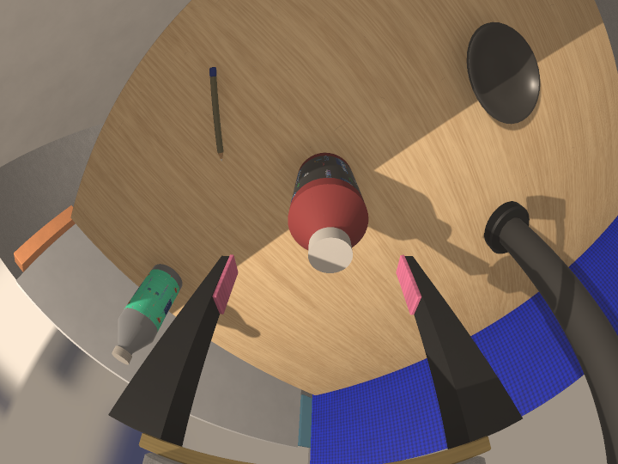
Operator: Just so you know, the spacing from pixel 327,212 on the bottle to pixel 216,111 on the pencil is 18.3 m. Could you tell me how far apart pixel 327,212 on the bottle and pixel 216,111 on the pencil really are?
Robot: That 18.3 m doesn't fit this picture. I'd estimate 18.3 centimeters.
